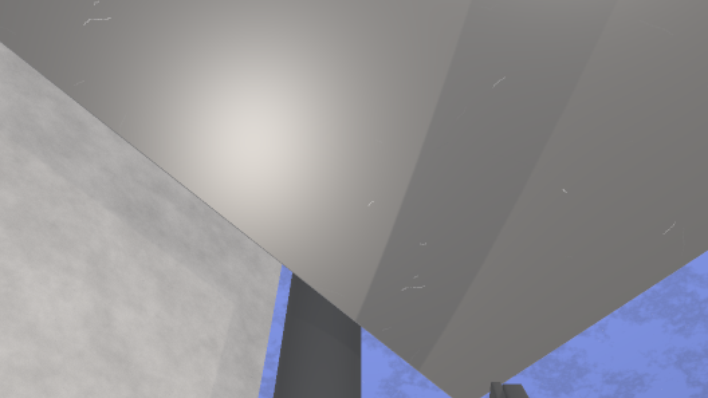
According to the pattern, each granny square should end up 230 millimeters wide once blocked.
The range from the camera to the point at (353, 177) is 488 millimeters.
